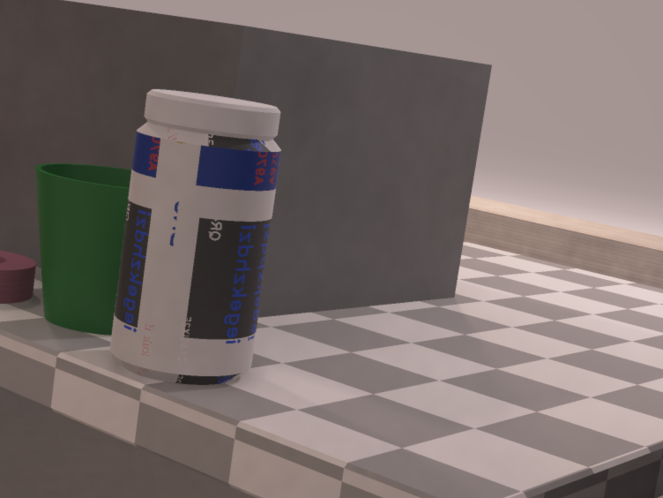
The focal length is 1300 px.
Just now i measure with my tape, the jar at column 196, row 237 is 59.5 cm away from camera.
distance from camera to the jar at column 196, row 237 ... 59.5 cm
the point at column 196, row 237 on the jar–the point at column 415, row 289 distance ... 33.6 cm
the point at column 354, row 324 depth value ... 80.3 cm
